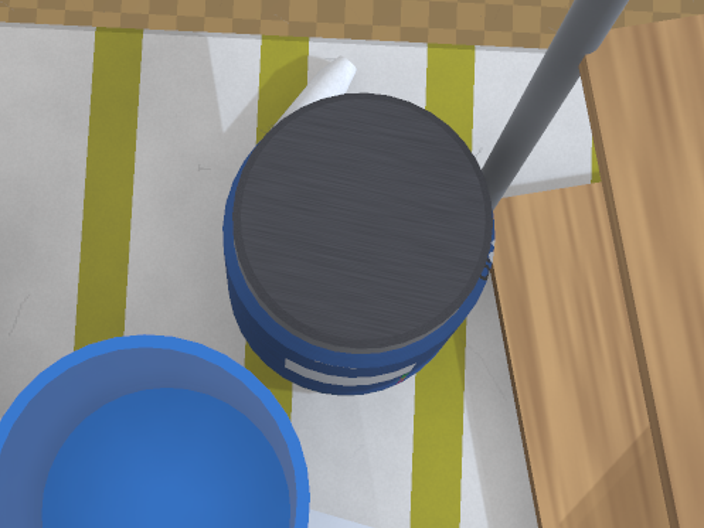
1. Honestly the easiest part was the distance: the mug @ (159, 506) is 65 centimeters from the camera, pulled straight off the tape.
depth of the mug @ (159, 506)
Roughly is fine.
65 centimeters
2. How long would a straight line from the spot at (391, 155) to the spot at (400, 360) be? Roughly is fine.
about 6 centimeters
